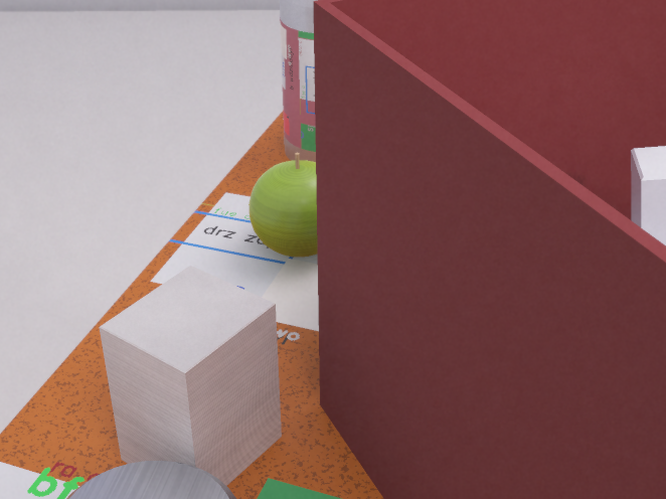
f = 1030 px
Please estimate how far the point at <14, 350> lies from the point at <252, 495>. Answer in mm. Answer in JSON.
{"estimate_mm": 1496}
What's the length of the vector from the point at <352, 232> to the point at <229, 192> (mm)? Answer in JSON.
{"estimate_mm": 297}
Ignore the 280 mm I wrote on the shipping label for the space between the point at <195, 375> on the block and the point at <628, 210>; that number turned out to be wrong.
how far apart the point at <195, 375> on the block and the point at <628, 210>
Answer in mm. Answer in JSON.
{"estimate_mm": 258}
